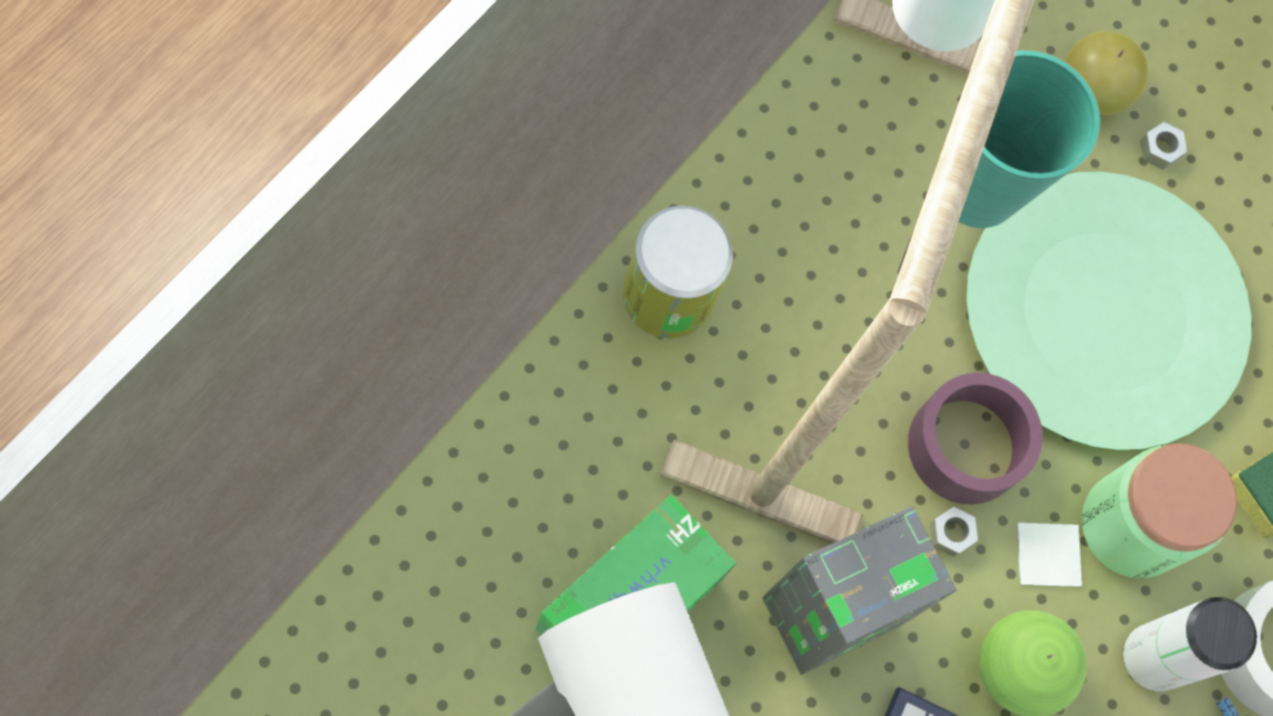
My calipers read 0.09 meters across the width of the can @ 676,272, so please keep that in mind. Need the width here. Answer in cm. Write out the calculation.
Actual size ≈ 9.0 cm (given)
So the width is 9.0 cm.
